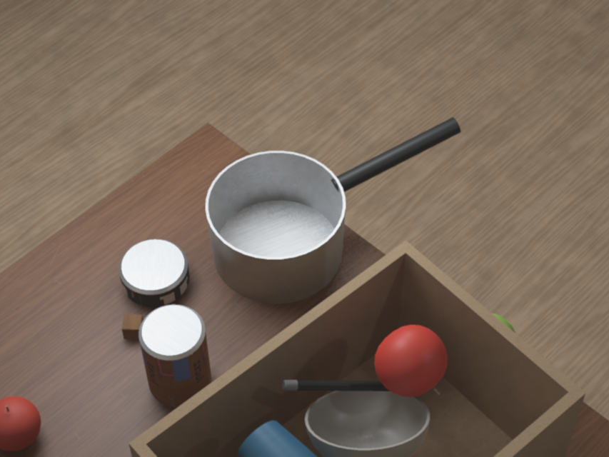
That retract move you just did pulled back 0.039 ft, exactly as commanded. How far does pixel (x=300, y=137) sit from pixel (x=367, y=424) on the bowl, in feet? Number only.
4.2

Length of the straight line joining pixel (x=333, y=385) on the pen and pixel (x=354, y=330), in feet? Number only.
0.3

